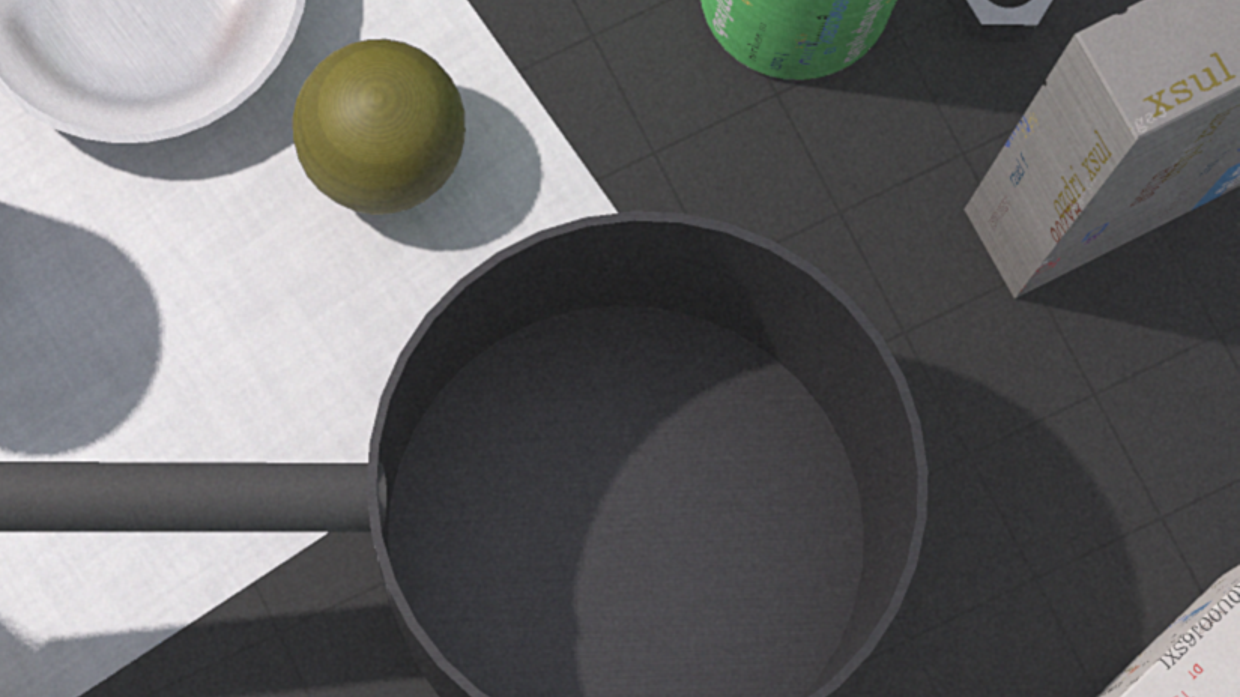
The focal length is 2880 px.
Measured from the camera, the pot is 38.1 inches away.
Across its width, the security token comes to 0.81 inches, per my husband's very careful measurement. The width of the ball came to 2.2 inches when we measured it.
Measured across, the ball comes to 2.2 inches.
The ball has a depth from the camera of 36.5 inches.
